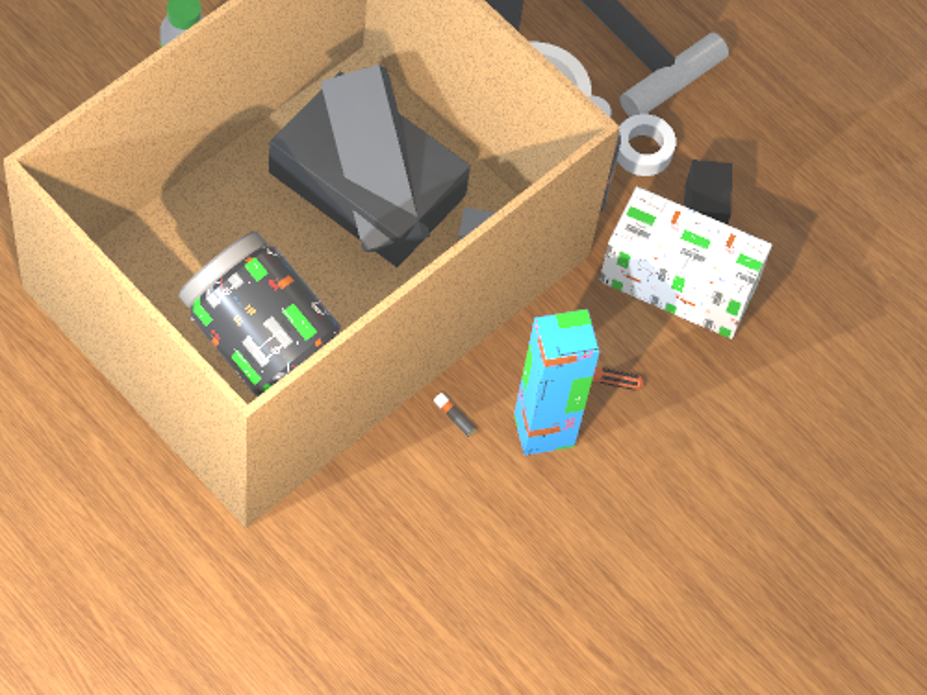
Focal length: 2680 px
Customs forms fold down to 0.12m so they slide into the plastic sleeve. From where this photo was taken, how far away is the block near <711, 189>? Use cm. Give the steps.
Actual size: about 4.1 cm
Opposite edges: (685, 191), (731, 191)
Apparent size = 731 - 685 = 46 px
Distance = focal length * actual size / apparent size = 2680 * 4.1 / 46 = 238.9 cm
